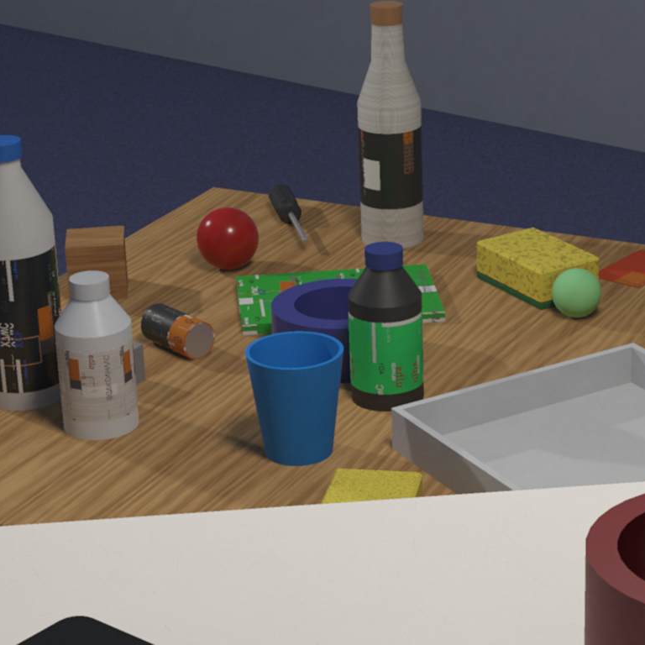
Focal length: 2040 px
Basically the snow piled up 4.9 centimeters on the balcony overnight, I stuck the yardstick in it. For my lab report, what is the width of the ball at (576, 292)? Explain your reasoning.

Distance ≈ 176.6 cm
Opposite edges: (553, 292), (600, 292)
Size in pixels = 600 - 553 = 47 px
Actual size = distance · size in pixels / focal length = 176.6 · 47 / 2040 = 4.1 cm
